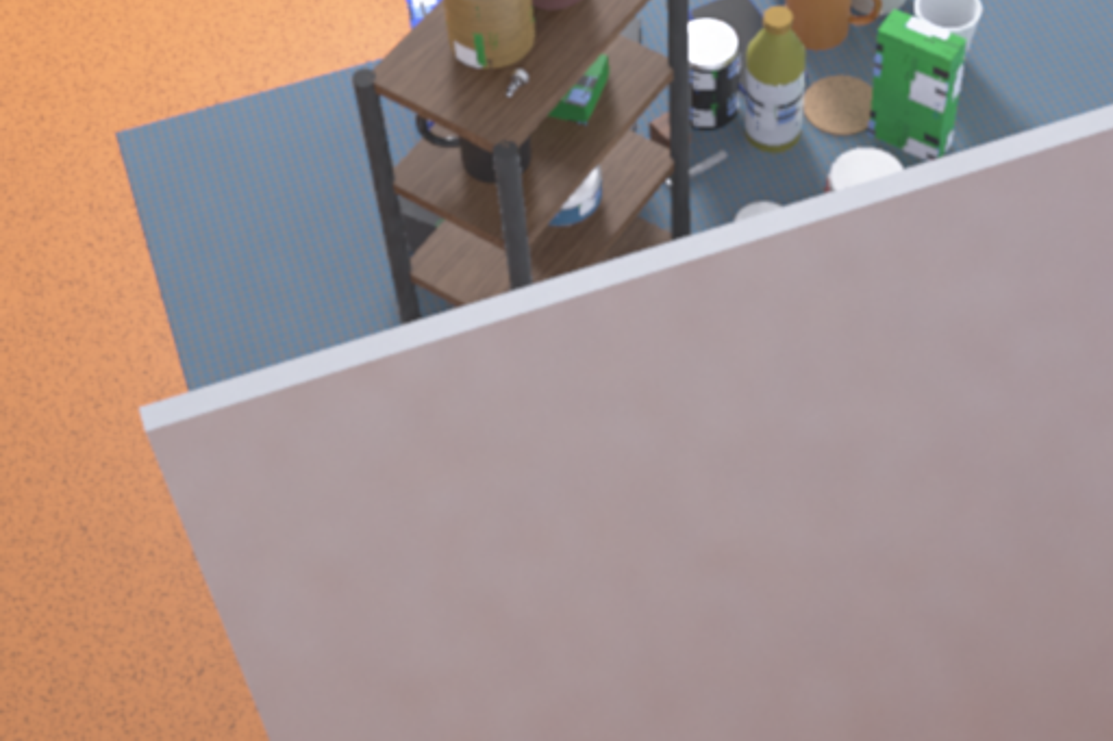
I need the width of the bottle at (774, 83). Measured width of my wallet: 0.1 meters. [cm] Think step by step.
Distance ≈ 218.9 cm
Edges: (745, 78), (802, 81)
Apparent span = √((802 − 745)² + (81 − 78)²) = 57 px
Focal length ≈ 2050 px
Real span = distance × apparent span ÷ focal length = 218.9 × 57 ÷ 2050 = 6.1 cm
